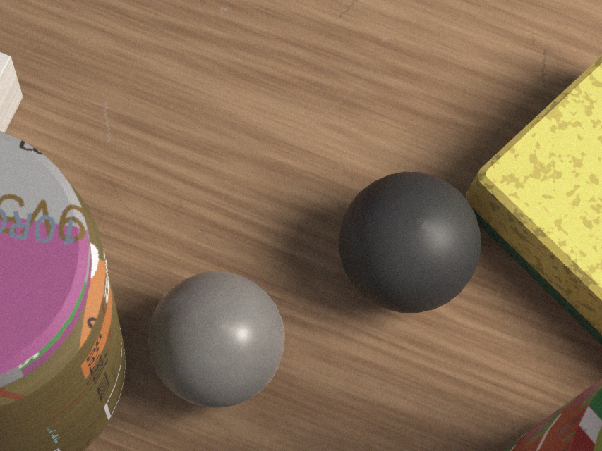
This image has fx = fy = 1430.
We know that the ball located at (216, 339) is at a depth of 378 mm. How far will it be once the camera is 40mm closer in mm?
338
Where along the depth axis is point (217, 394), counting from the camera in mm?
384
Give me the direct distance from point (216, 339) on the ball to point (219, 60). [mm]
103
